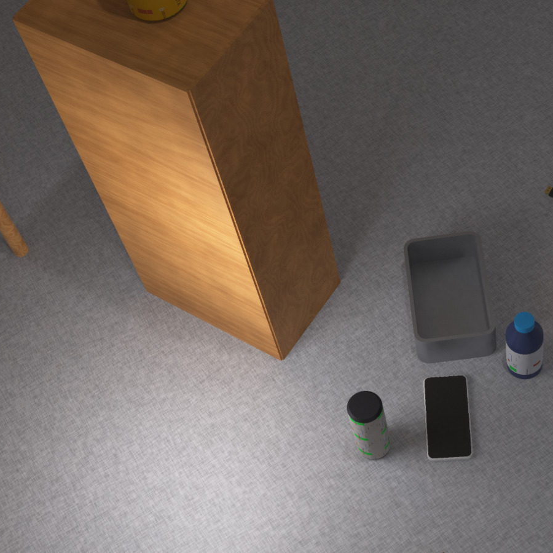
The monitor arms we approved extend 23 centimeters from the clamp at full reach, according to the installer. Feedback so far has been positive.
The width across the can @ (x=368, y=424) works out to 5 centimeters.
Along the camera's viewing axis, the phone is 181 centimeters out.
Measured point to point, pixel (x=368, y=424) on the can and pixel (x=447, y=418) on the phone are 17 centimeters apart.
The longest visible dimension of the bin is 22 centimeters.
